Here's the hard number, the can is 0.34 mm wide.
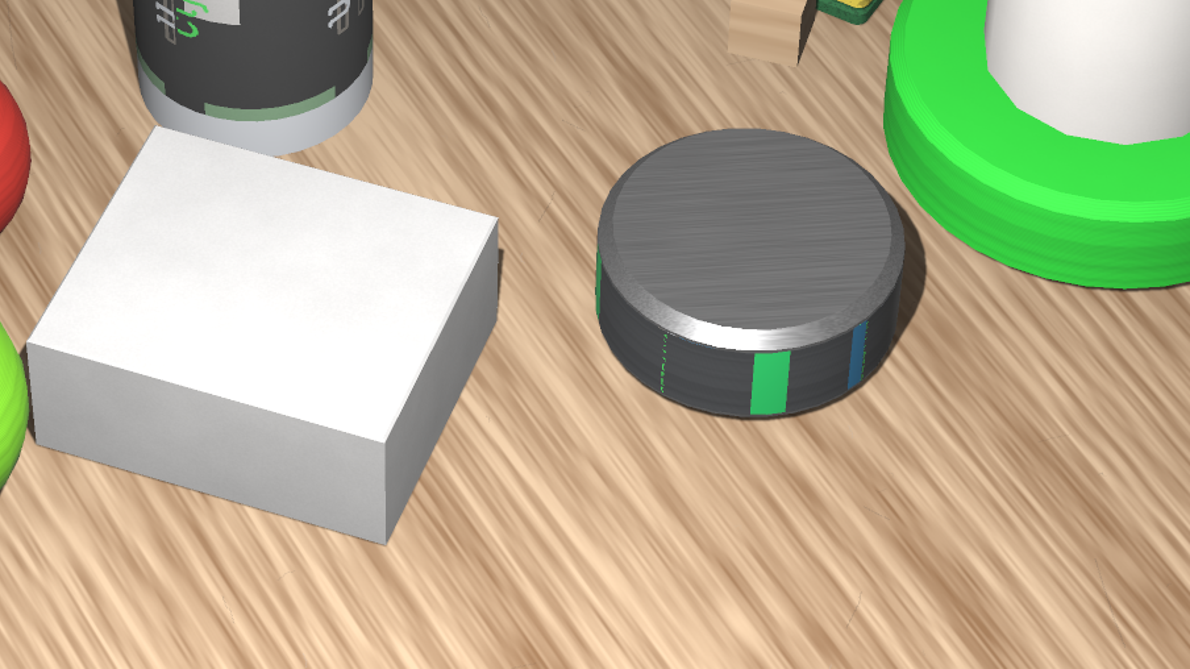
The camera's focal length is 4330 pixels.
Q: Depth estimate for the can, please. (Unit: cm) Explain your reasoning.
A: 0.34 mm can't be right, so I'll go by the picture.
Actual span ≈ 8.4 cm
Edges: (596, 255), (899, 289)
Span in the image = √((899 - 596)² + (289 - 255)²) = 305 px
Distance = focal length × actual span / span in the image = 4330 × 8.4 / 305 = 119.3 cm
